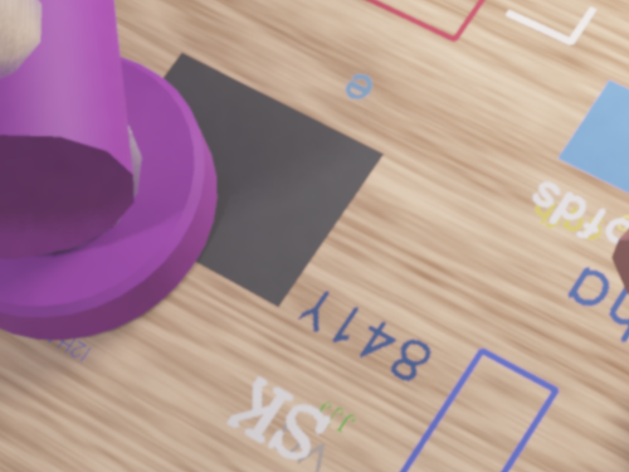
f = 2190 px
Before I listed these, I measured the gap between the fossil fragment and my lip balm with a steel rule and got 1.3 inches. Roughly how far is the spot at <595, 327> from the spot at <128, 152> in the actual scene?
The distance is about 9.1 inches.
